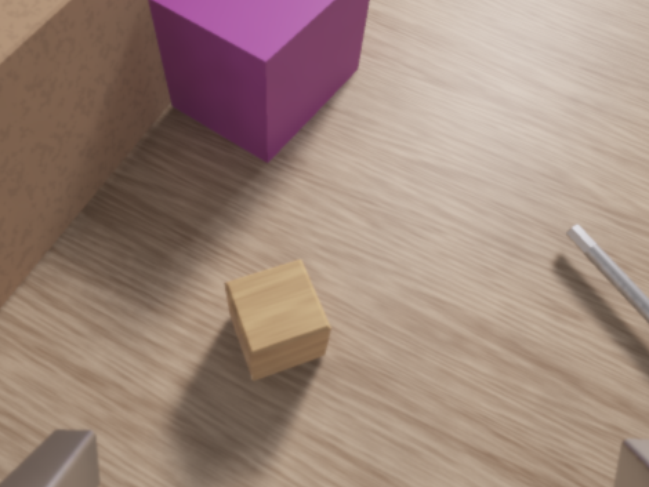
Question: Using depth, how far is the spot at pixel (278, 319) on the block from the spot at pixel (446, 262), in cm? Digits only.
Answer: 7.4

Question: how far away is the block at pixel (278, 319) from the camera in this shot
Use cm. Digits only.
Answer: 15.8

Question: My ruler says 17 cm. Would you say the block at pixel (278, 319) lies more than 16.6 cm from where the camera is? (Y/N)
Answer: Y

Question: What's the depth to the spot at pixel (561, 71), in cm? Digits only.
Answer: 28.1

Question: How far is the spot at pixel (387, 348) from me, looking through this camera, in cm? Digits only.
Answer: 19.6

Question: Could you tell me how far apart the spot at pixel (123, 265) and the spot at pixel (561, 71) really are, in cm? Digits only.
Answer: 22.9

